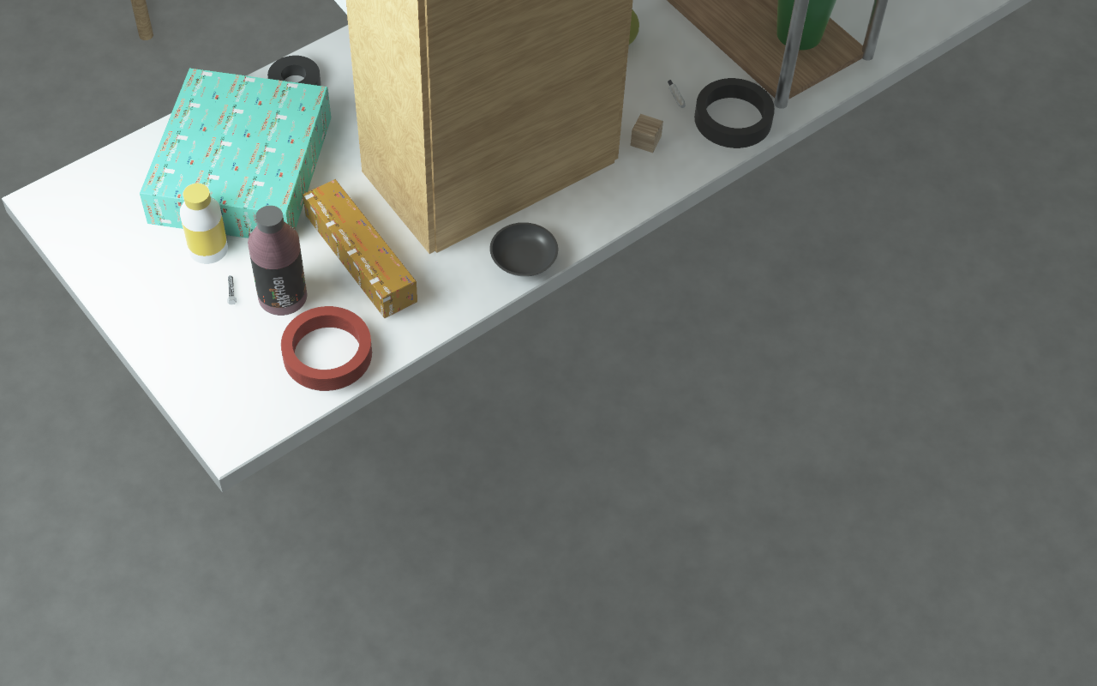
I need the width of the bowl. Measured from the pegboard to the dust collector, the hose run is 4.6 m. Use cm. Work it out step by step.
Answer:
Depth ≈ 198.6 cm
Edge pixels: (489, 249), (557, 249)
Apparent size = 557 - 489 = 68 px
Focal length ≈ 1660 px
Actual size = depth · apparent size / focal length = 198.6 · 68 / 1660 = 8.1 cm
